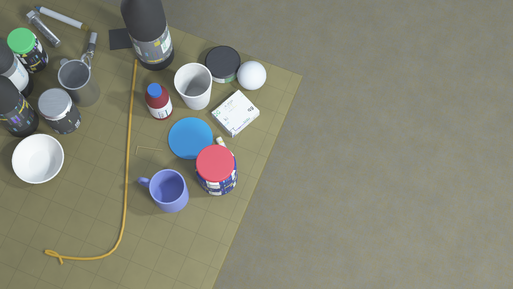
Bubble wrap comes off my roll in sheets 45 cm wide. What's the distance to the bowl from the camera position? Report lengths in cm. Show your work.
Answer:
Physical size ≈ 11.3 cm
Opposite edges: (12, 158), (63, 158)
Apparent size = 63 - 12 = 51 px
Focal length ≈ 770 px
Depth = focal length × physical size / apparent size = 770 × 11.3 / 51 = 170.6 cm
